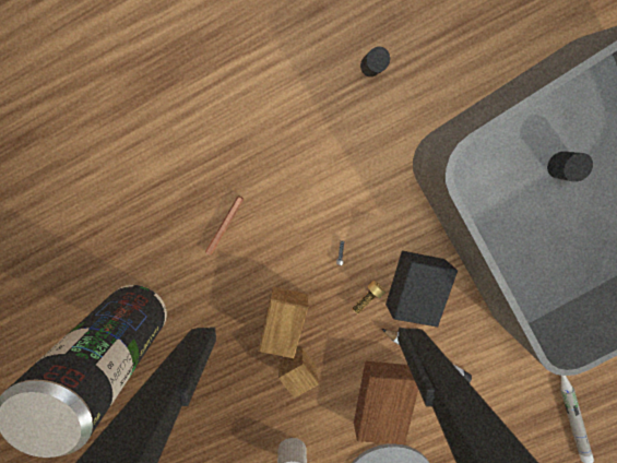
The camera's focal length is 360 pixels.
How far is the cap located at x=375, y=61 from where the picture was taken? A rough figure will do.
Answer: 25 centimeters
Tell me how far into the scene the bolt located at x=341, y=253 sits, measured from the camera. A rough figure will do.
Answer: 32 centimeters
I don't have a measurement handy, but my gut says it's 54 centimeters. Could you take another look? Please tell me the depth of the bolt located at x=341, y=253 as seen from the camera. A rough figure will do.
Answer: 32 centimeters
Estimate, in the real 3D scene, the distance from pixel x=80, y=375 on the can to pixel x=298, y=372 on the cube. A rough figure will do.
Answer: 17 centimeters
